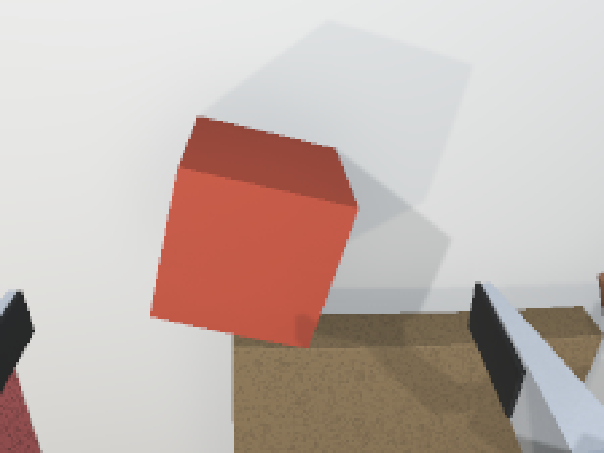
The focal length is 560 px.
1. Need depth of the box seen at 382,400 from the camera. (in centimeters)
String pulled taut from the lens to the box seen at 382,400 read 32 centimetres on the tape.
32cm
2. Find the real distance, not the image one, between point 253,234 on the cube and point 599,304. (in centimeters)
26cm
